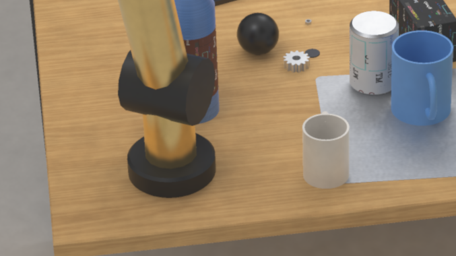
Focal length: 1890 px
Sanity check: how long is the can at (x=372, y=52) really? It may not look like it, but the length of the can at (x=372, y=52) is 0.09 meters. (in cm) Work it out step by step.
Physical span = 9.0 cm (as stated)
Answer: 9.0 cm
